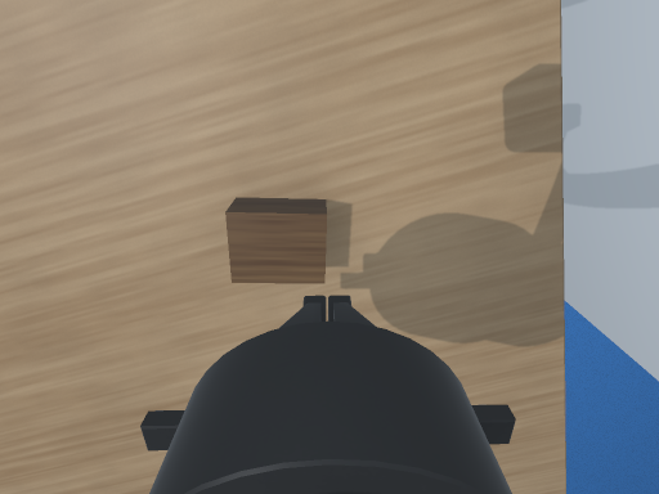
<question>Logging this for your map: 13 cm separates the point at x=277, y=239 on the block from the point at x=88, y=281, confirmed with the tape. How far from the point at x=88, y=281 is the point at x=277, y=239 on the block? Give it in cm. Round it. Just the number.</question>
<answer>13</answer>
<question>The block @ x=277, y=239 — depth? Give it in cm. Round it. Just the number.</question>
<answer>19</answer>
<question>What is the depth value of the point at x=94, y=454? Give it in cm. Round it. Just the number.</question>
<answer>29</answer>
